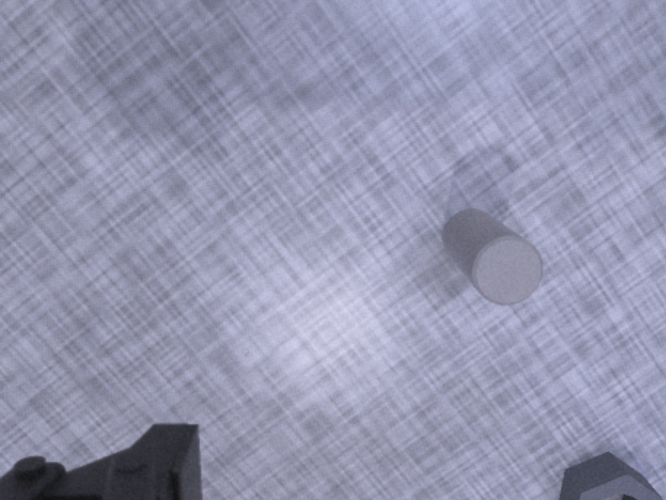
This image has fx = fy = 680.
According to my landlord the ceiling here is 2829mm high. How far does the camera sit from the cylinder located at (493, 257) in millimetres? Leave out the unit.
195
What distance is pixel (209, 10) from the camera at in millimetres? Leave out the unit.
227
